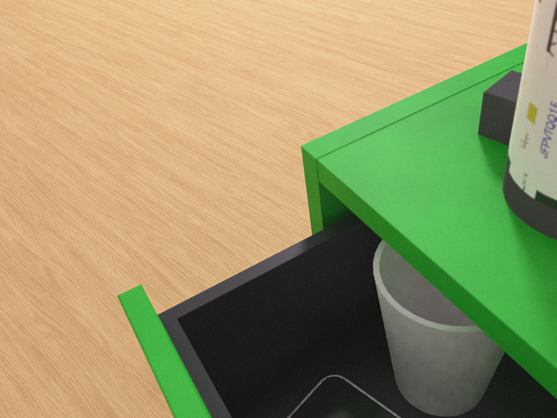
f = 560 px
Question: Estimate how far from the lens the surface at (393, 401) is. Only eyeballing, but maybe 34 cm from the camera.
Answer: About 32.8 cm

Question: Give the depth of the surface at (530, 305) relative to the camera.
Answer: About 20.4 cm

